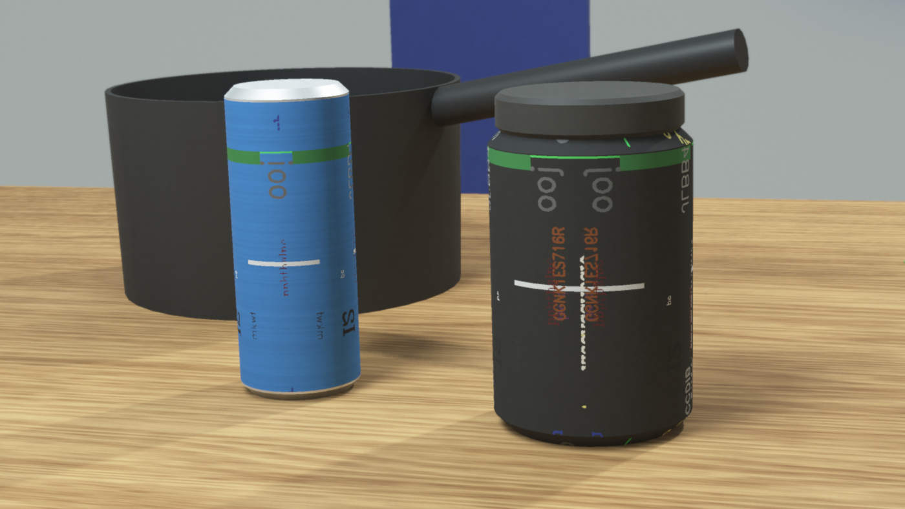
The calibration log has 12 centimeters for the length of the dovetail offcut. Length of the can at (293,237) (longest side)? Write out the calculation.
Distance from the camera ≈ 65.8 cm
Edge pixels: (285, 80), (299, 400)
Size in pixels = √((299 − 285)² + (400 − 80)²) = 320 px
Focal length ≈ 1550 px
True size = distance from the camera × size in pixels / focal length = 65.8 × 320 / 1550 = 13.6 cm
